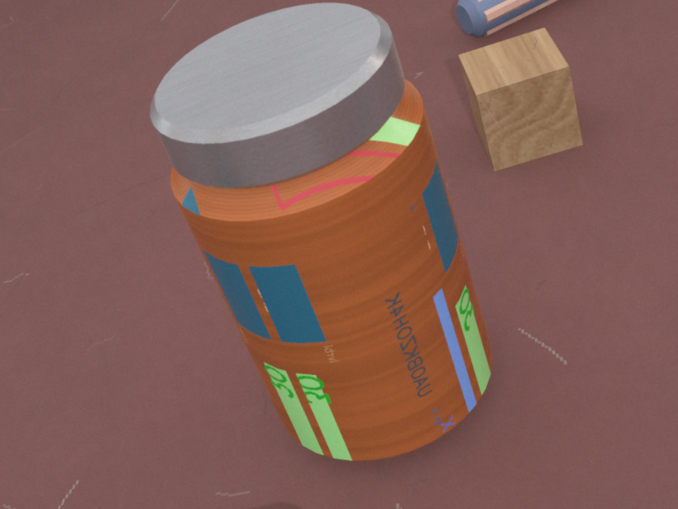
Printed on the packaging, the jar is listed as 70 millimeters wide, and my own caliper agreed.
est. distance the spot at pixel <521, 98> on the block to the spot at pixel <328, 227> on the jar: 173 millimeters.
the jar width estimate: 70 millimeters.
